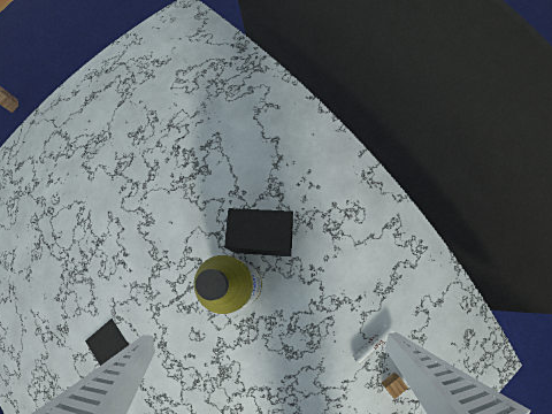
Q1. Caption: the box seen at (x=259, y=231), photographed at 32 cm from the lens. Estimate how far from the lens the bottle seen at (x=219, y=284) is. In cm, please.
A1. 23.5 cm.

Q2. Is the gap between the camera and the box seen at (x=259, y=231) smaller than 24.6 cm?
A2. No.

